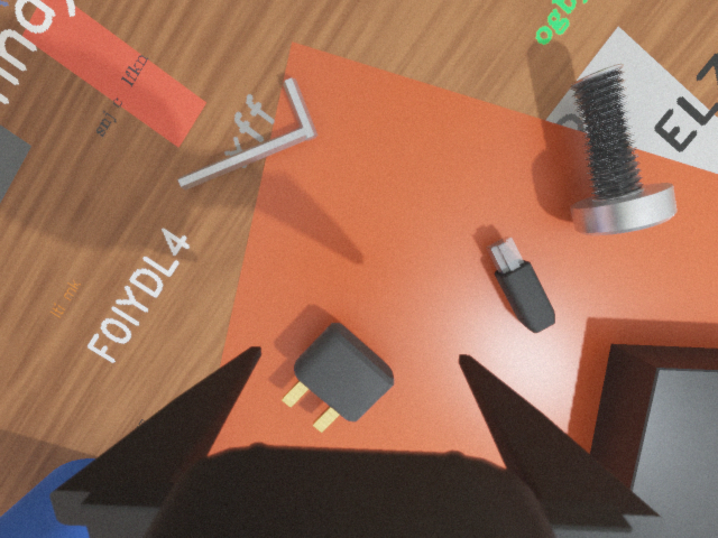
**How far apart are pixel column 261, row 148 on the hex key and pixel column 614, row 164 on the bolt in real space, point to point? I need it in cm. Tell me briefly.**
About 15.9 centimetres apart.

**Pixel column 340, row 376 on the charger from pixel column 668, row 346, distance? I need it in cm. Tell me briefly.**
Roughly 18.3 centimetres in a straight line.

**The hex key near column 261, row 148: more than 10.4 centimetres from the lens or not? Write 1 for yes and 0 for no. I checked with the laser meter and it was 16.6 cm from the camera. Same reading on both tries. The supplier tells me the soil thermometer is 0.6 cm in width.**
1

